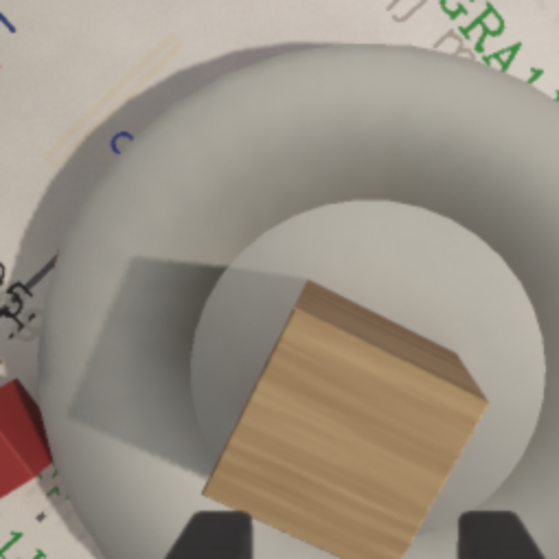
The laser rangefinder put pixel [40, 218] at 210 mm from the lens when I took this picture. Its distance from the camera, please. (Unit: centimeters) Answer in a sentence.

The distance between the lens and pixel [40, 218] is 21 centimeters.

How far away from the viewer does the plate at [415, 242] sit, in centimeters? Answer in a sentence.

The depth of the plate at [415, 242] is 19.4 centimeters.

